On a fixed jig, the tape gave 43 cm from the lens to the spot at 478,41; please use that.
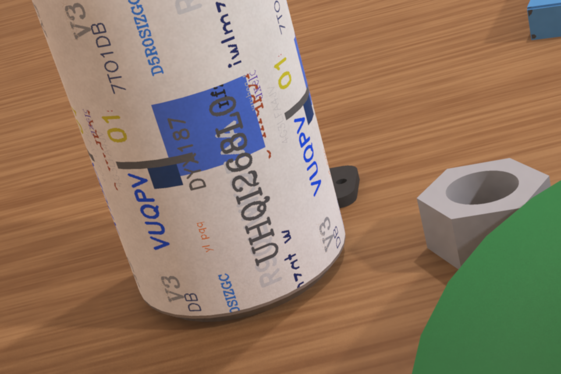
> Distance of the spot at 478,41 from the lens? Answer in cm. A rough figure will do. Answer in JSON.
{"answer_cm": 43}
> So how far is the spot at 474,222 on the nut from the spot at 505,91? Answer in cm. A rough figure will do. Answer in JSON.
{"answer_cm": 13}
